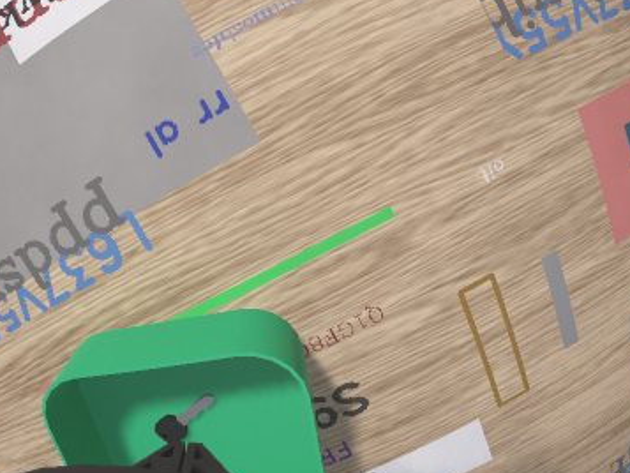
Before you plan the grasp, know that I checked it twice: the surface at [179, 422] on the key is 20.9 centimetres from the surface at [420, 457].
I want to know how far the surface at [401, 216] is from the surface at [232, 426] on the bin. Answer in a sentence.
Going straight from the surface at [232, 426] on the bin to the surface at [401, 216] covers 20.6 centimetres.
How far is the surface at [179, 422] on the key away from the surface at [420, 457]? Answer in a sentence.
The straight-line distance between the surface at [179, 422] on the key and the surface at [420, 457] is 20.9 centimetres.
